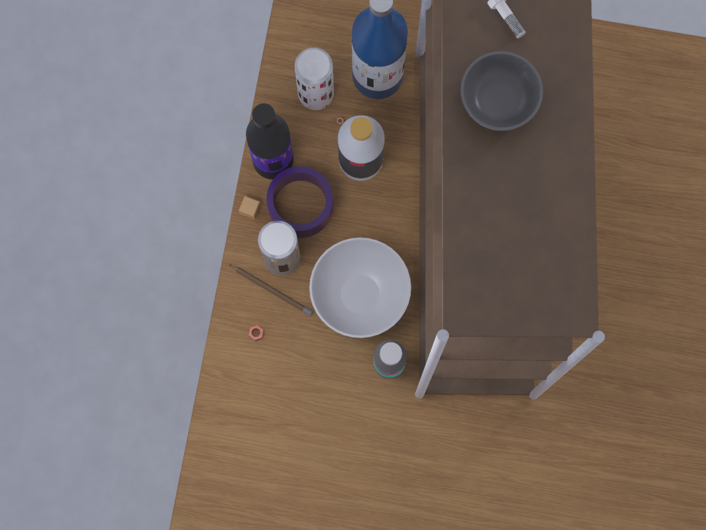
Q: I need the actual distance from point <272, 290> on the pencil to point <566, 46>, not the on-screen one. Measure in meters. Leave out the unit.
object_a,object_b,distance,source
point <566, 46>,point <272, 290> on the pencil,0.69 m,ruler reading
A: 0.69
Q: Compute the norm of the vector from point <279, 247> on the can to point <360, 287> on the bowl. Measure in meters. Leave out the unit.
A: 0.17
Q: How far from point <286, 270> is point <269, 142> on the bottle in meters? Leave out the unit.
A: 0.2
